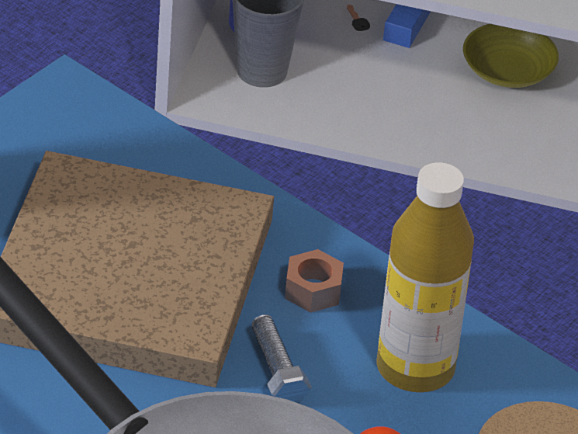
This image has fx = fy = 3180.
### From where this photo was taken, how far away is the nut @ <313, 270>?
About 7.4 ft.

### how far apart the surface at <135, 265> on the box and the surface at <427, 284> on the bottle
Estimated: 0.7 ft.

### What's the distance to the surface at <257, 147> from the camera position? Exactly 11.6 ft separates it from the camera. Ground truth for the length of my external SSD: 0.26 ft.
The stated value is 11.6 ft.

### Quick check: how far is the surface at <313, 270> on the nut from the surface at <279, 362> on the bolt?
It comes to 0.4 ft.

